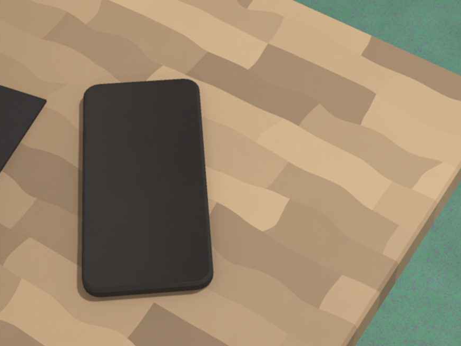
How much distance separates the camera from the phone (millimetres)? 562
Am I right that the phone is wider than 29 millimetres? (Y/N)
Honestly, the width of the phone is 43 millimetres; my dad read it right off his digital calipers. Y
